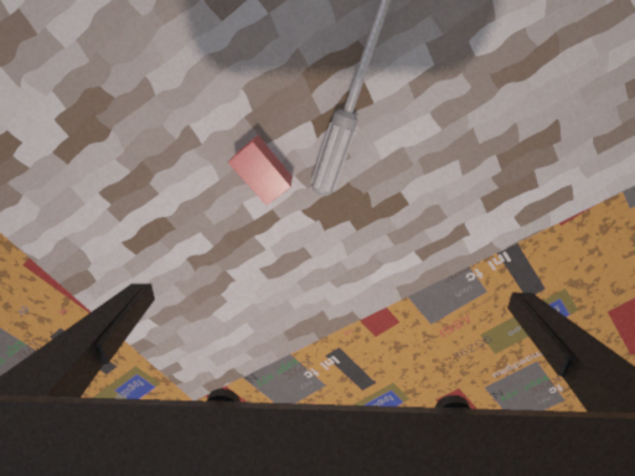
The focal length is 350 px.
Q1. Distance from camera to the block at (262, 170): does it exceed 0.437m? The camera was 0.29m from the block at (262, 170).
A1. No

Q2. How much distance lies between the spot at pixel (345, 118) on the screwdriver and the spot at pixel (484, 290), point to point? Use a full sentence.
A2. As the crow flies, the spot at pixel (345, 118) on the screwdriver to the spot at pixel (484, 290) is 0.247m.

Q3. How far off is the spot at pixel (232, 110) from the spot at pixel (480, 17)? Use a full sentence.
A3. The straight-line distance between the spot at pixel (480, 17) and the spot at pixel (232, 110) is 0.211m.

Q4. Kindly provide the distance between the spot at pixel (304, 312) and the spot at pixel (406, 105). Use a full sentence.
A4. Measured in 3D, the distance from the spot at pixel (304, 312) to the spot at pixel (406, 105) is 0.238m.

